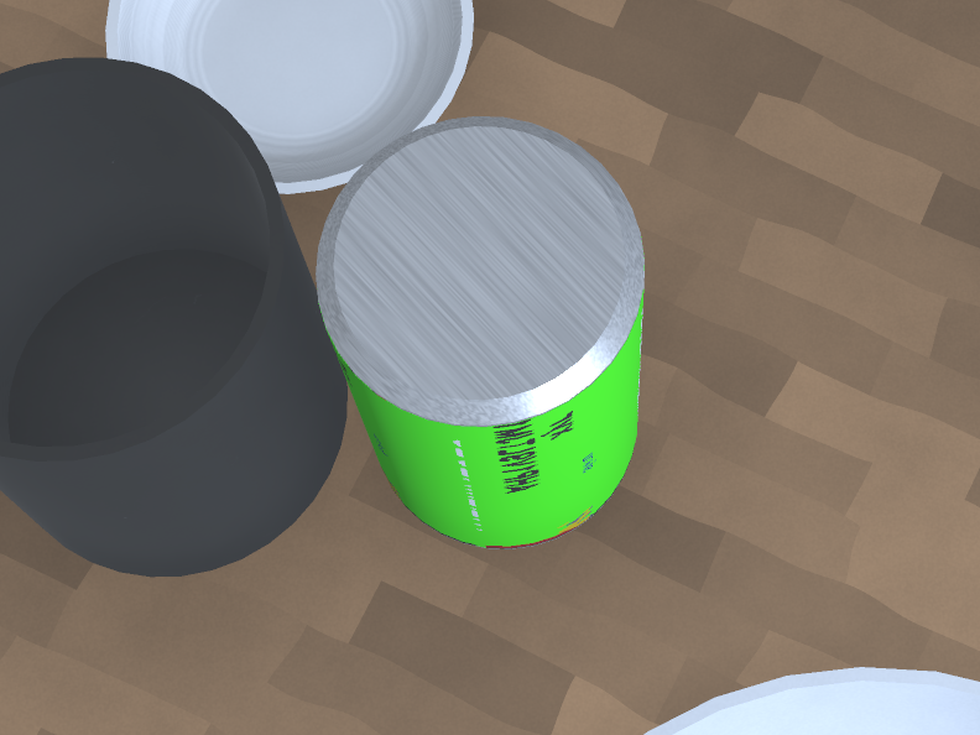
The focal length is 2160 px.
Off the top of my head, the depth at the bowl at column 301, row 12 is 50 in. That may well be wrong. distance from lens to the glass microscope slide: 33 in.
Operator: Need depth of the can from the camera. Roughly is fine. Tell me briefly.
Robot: Somewhere near 17 in.
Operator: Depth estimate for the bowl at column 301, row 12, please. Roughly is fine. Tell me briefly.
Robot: 23 in from the camera.
